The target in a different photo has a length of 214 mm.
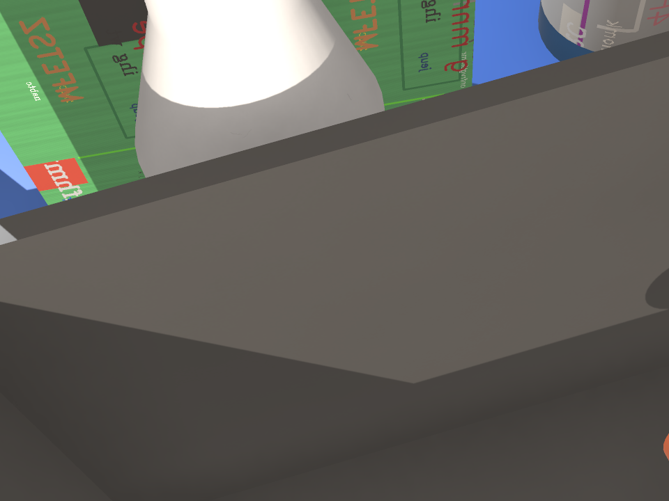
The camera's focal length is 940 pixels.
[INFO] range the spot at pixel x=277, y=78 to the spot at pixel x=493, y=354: 124 mm.
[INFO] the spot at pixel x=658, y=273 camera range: 259 mm.
